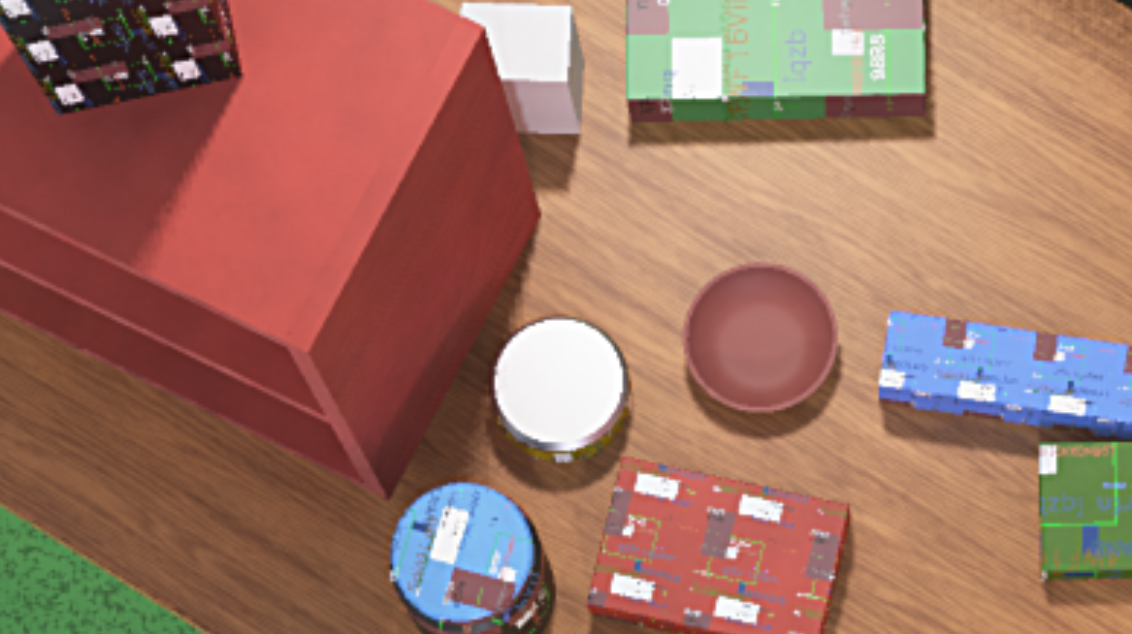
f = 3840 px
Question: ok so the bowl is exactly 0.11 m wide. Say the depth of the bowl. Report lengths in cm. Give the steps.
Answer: Physical span = 11.0 cm (your figure)
Edge pixels: (685, 337), (836, 337)
Apparent span = 836 - 685 = 151 px
Depth = focal length * physical span / apparent span = 3840 * 11.0 / 151 = 279.7 cm
